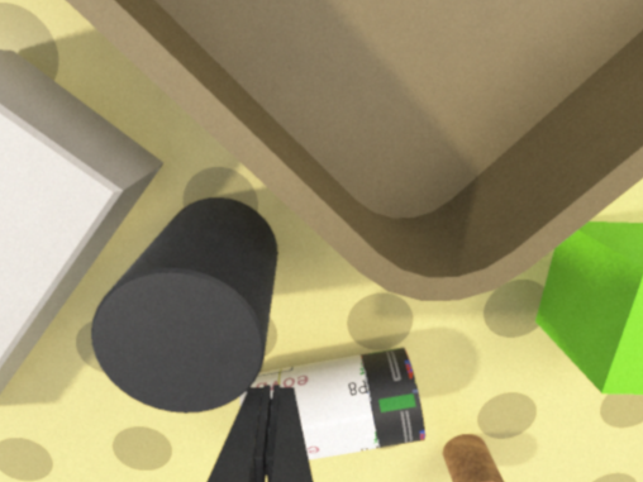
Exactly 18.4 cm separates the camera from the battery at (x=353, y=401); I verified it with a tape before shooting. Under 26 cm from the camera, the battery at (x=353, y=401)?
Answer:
yep
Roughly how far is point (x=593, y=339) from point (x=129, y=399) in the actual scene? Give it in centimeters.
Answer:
roughly 21.4 cm
